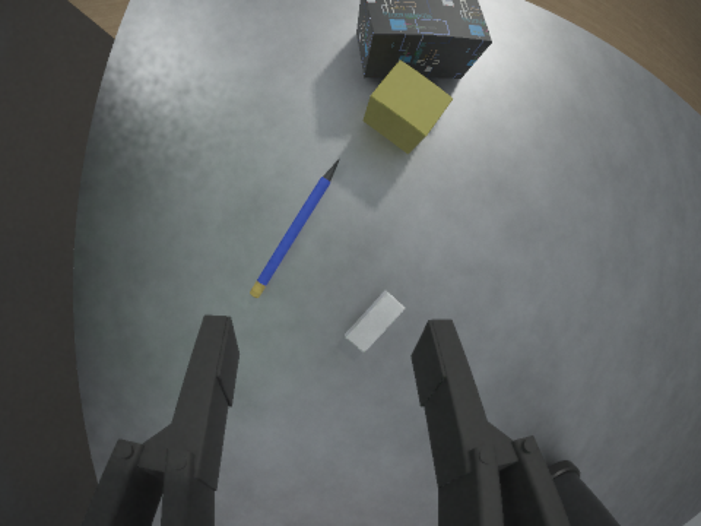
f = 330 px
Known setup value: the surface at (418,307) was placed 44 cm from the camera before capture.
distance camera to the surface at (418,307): 44 cm.
